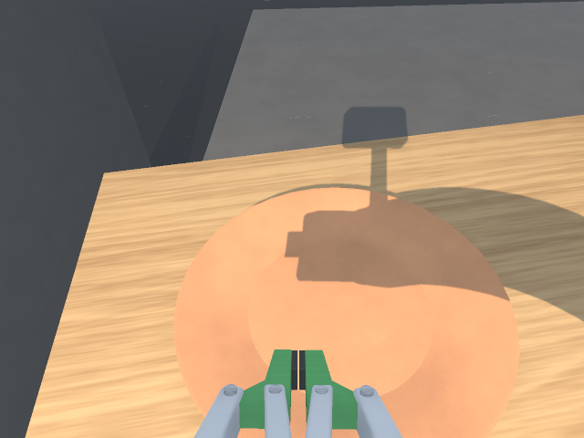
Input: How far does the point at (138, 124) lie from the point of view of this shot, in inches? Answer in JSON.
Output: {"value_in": 73.1}
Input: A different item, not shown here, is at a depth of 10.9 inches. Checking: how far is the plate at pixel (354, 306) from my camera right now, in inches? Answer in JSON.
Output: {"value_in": 12.2}
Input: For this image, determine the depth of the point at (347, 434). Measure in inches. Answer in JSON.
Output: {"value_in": 9.3}
